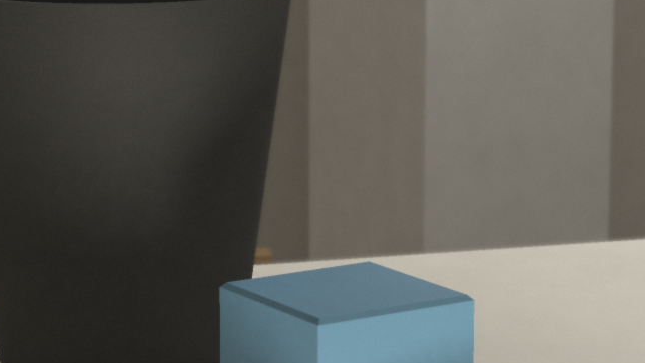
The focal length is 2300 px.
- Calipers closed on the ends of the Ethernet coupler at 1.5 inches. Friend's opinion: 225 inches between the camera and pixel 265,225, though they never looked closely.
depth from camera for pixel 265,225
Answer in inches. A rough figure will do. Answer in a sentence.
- Relative to the camera, pixel 265,225 sits at a depth of 182 inches.
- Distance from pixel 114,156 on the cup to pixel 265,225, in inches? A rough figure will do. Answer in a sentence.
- Between pixel 114,156 on the cup and pixel 265,225, the distance is 160 inches.
